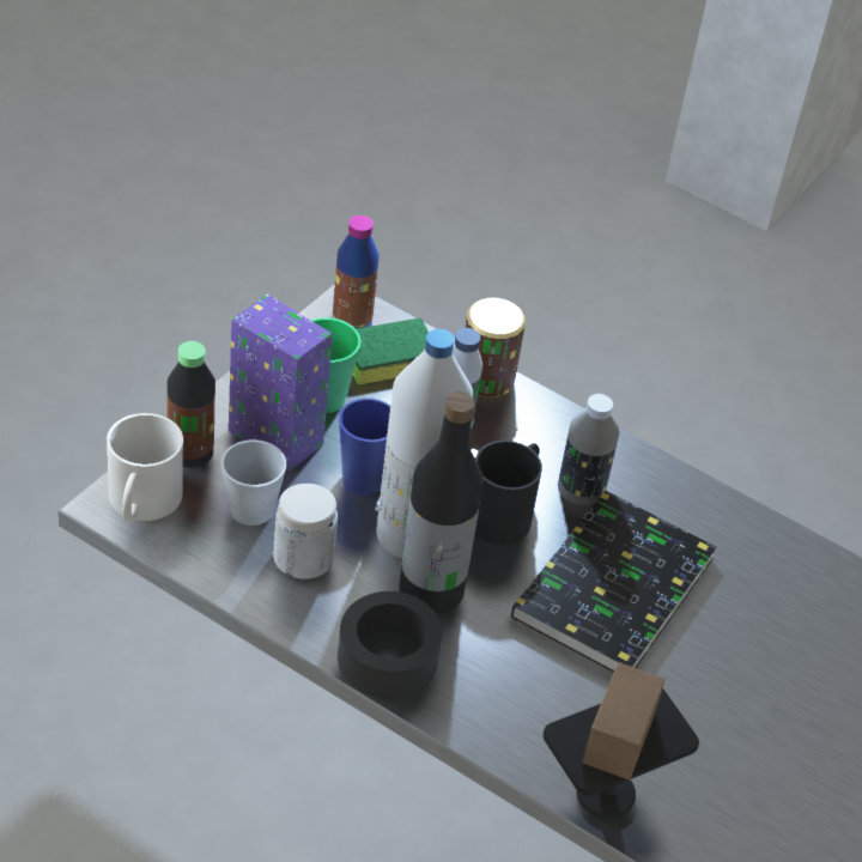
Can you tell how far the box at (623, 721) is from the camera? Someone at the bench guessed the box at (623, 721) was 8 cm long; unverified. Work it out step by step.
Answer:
Real span: about 10.6 cm
Edges: (604, 770), (641, 671)
Span in pixels = sqrt((641 - 604)^2 + (770 - 671)^2) = 106 px
Focal length: about 1890 px
Distance from the camera = focal length * real span / span in pixels = 1890 * 10.6 / 106 = 189.0 cm
